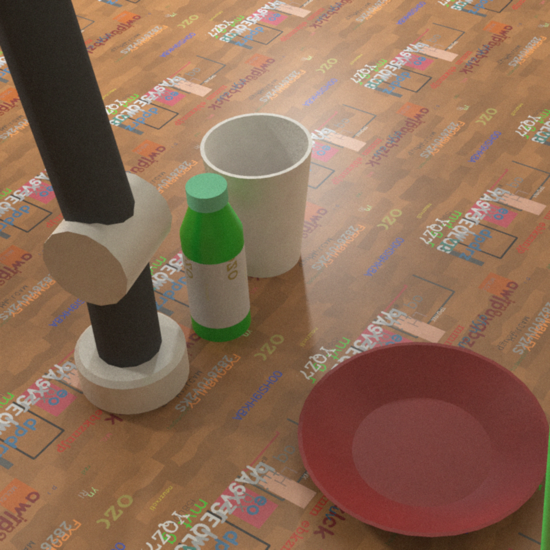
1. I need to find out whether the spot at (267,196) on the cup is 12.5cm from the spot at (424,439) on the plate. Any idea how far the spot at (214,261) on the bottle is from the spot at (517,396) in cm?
Around 23.7cm.
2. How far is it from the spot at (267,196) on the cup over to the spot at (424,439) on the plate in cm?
Around 21.9cm.
